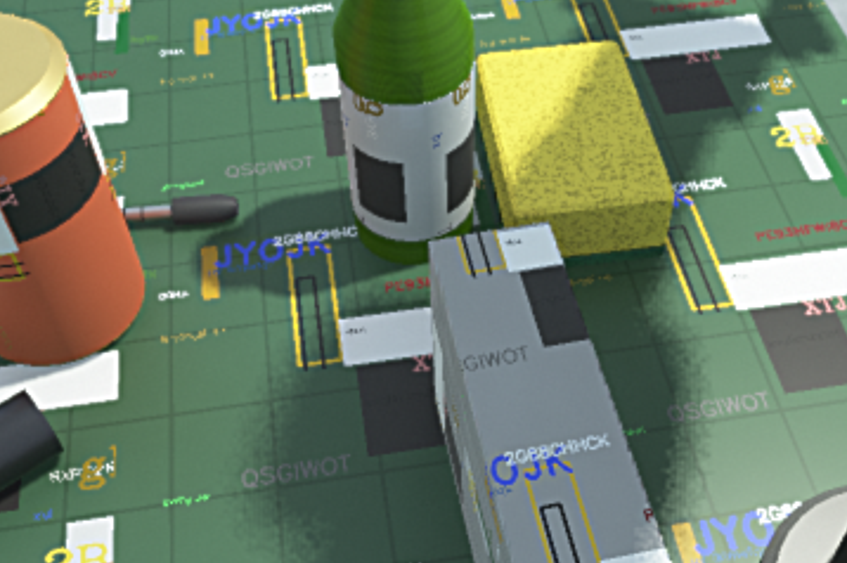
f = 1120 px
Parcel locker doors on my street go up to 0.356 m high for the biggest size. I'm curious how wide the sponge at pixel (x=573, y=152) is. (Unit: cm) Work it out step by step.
Distance from the camera ~ 45.5 cm
Edge pixels: (489, 165), (656, 145)
Apparent size = sqrt((656 - 489)**2 + (165 - 145)**2) = 168 px
True size = distance from the camera * apparent size / focal length = 45.5 * 168 / 1120 = 6.8 cm
